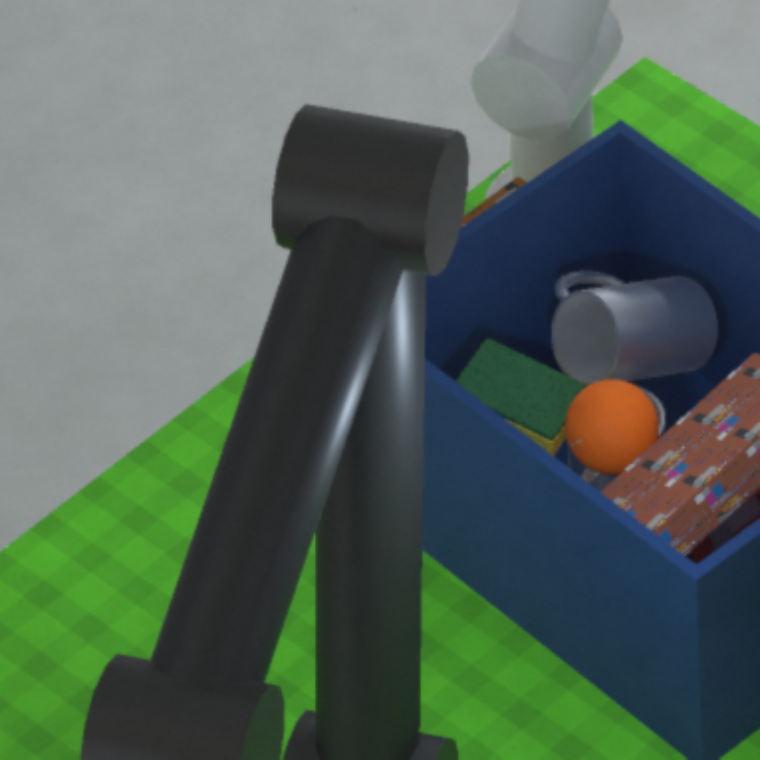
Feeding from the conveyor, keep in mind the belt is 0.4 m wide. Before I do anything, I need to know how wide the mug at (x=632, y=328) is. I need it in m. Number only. 0.08
